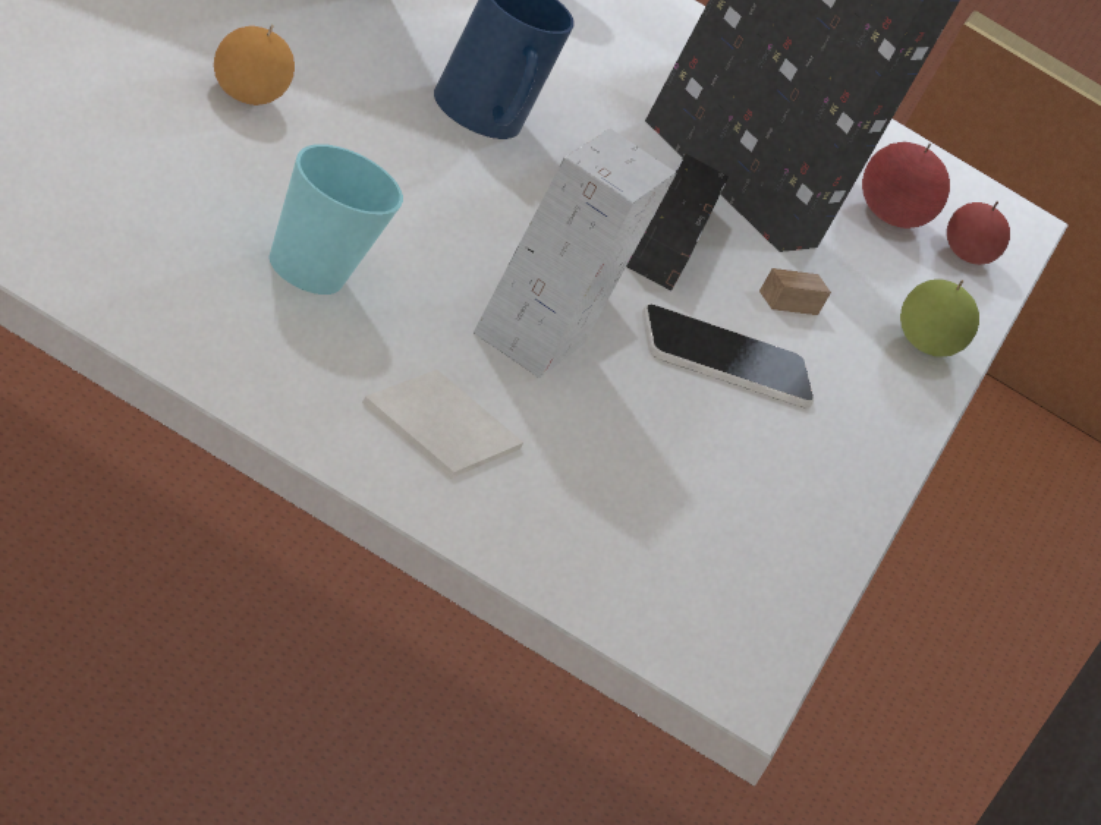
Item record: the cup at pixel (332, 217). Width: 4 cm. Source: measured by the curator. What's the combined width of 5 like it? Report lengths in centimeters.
20 cm.

